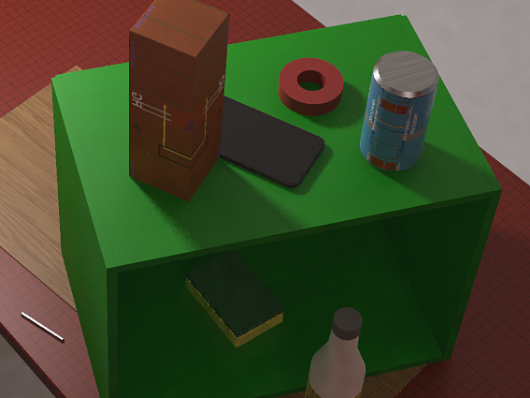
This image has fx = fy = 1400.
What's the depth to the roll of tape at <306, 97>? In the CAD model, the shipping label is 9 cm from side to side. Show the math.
True span: about 7.0 cm
Edge pixels: (278, 81), (341, 91)
Span in pixels = sqrt((341 - 278)^2 + (91 - 81)^2) = 64 px
Depth = focal length * true span / span in pixels = 1400 * 7.0 / 64 = 153.1 cm
